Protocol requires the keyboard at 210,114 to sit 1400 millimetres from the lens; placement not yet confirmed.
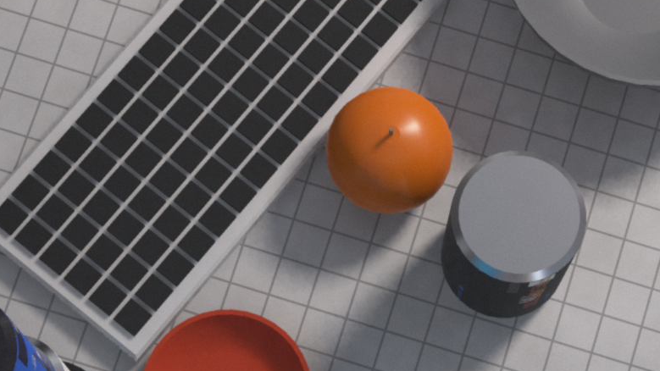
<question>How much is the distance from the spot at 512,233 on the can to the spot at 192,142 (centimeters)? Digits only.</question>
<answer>21.7</answer>
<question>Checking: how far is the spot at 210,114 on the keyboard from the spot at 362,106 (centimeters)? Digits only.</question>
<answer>10.2</answer>
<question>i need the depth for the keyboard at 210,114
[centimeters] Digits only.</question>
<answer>117.6</answer>
